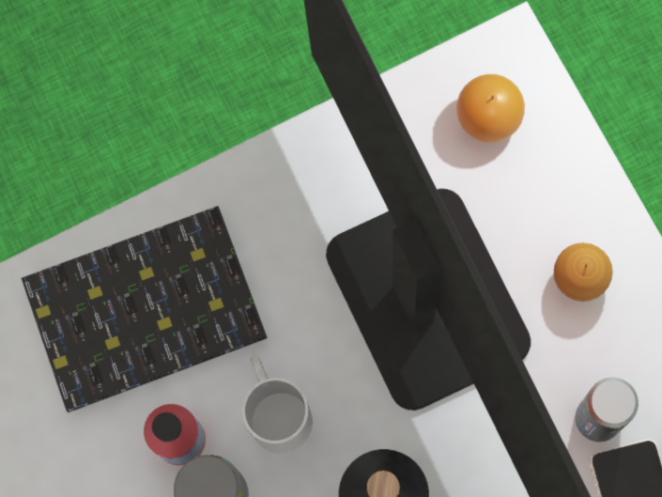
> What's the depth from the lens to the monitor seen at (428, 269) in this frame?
about 1.64 m
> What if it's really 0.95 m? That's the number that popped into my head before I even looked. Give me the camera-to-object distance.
about 1.64 m
